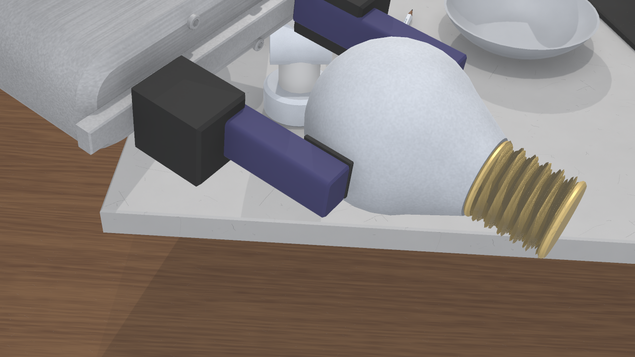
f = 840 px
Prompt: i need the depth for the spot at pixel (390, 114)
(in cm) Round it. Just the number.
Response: 23

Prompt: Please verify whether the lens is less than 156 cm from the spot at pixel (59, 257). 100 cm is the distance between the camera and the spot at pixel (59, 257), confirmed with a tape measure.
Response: yes

